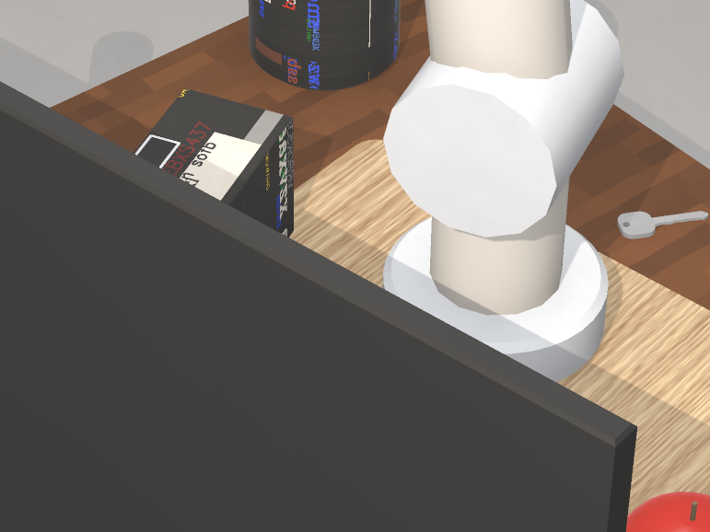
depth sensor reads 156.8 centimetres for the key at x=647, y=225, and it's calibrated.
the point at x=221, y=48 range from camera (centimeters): 170.3
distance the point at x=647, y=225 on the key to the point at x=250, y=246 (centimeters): 94
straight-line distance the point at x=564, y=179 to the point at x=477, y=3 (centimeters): 11.4
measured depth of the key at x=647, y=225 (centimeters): 156.8
